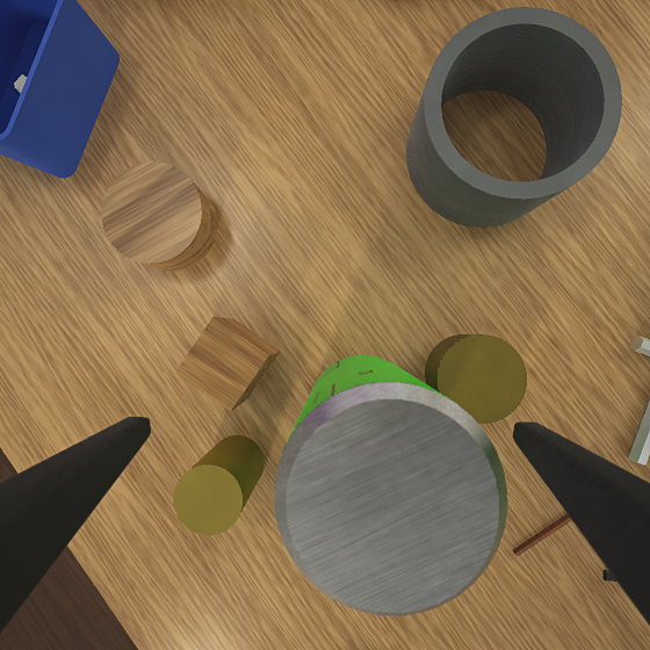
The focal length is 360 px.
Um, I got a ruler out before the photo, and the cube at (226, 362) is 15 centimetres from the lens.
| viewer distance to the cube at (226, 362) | 15 centimetres |
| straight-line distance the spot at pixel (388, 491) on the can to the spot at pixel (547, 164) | 17 centimetres |
